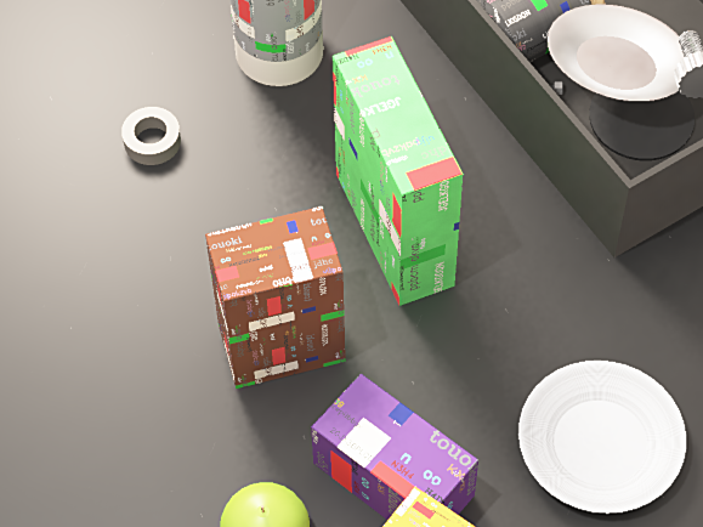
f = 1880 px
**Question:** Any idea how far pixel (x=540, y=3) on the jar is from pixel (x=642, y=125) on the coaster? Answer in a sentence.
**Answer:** The distance from pixel (x=540, y=3) on the jar to pixel (x=642, y=125) on the coaster is 0.5 ft.

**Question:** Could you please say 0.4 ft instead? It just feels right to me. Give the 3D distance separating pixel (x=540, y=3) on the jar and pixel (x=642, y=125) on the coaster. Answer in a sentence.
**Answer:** Pixel (x=540, y=3) on the jar and pixel (x=642, y=125) on the coaster are 0.5 ft apart.

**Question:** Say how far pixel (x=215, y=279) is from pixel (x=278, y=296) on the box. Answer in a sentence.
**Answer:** The Euclidean distance from pixel (x=278, y=296) on the box to pixel (x=215, y=279) measures 0.2 ft.

